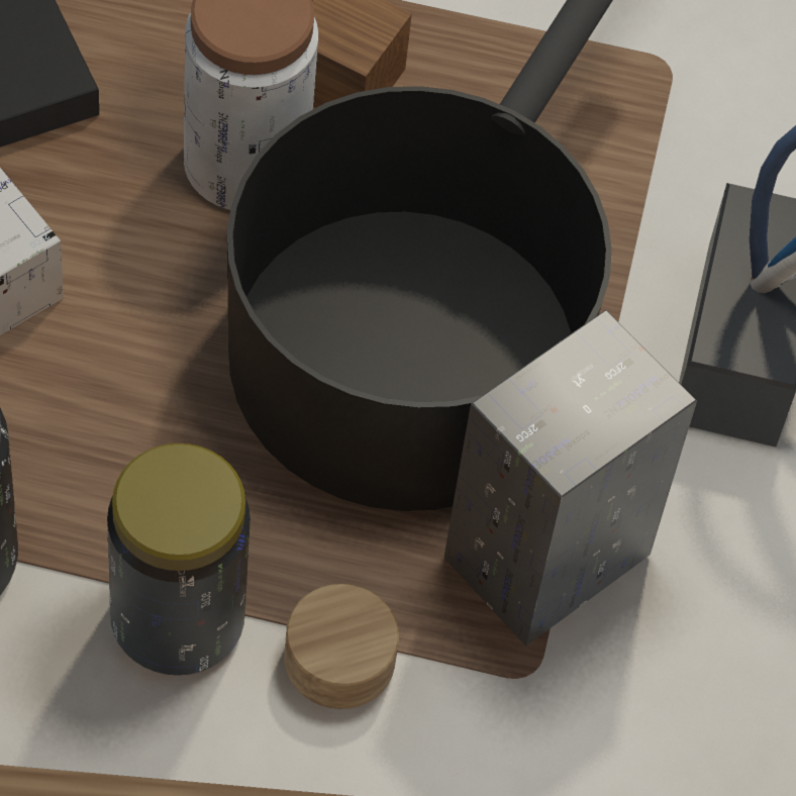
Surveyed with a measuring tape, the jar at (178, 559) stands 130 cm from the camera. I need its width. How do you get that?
Depth = 130.0 cm, as given
Opposite edges: (108, 559), (247, 559)
Apparent size = 247 - 108 = 139 px
Focal length ≈ 3000 px
Physical size = depth × apparent size / focal length = 130.0 × 139 / 3000 = 6.0 cm
